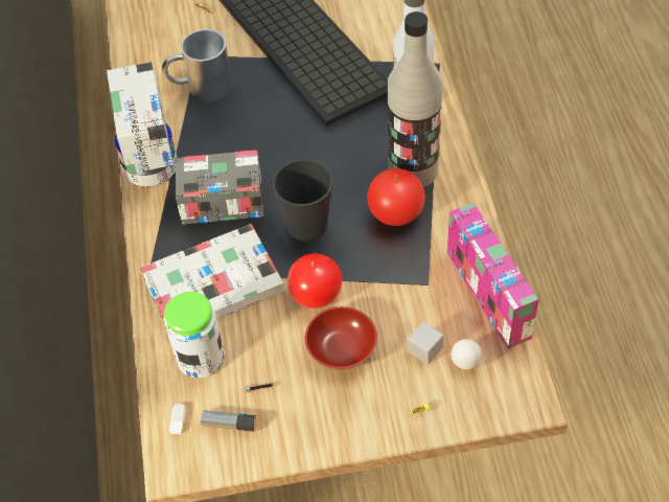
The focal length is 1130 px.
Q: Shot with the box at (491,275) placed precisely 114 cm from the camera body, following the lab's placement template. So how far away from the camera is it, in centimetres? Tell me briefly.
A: 114 cm from the camera.
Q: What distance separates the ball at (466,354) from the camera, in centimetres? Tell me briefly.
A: 114 cm.
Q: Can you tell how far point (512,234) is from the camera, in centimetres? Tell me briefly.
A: Depth: 201 cm.
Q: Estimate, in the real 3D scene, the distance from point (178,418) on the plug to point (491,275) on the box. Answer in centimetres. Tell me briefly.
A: 35 cm
